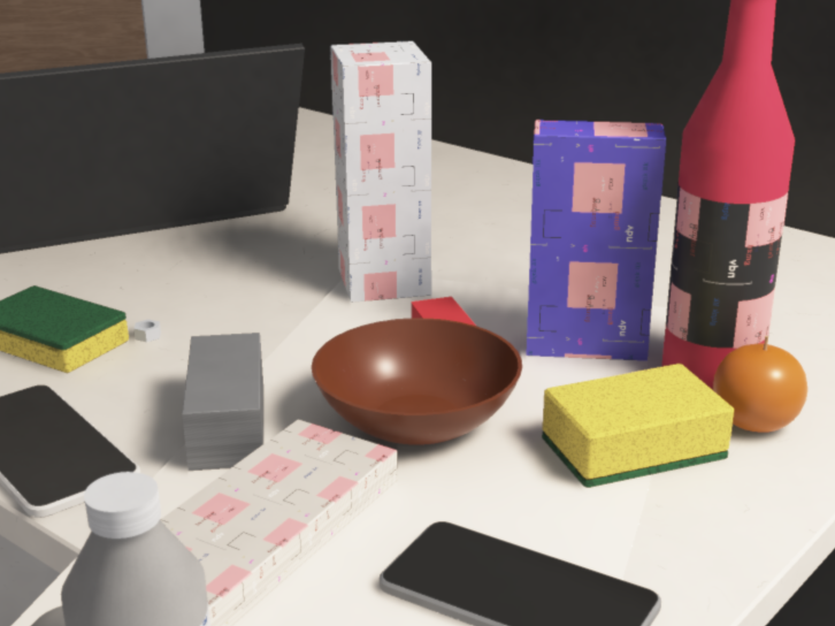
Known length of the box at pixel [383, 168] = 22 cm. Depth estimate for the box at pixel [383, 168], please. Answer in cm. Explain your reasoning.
Physical span = 22.0 cm (given)
Edges: (380, 42), (389, 298)
Apparent span = sqrt((389 - 380)^2 + (298 - 42)^2) = 256 px
Focal length: about 1240 px
Depth = focal length * physical span / apparent span = 1240 * 22.0 / 256 = 106.6 cm
